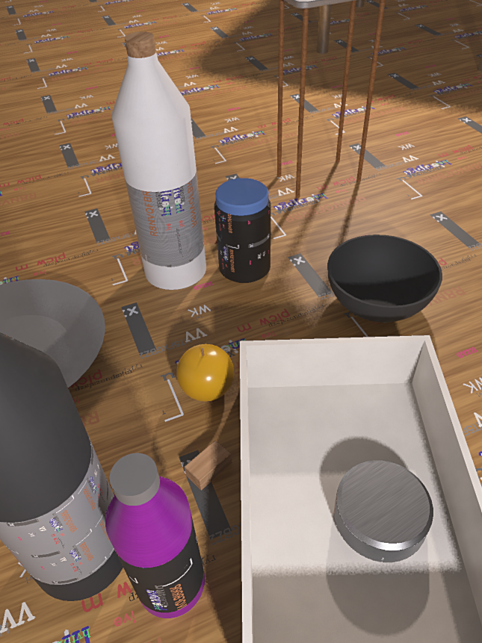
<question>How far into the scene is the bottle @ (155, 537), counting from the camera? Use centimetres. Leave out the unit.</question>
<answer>36.5</answer>
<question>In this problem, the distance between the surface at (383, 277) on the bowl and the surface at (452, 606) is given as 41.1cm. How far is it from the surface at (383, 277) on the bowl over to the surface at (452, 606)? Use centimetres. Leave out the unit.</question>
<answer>41.1</answer>
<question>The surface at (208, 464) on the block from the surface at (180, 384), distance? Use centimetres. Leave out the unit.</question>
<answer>9.8</answer>
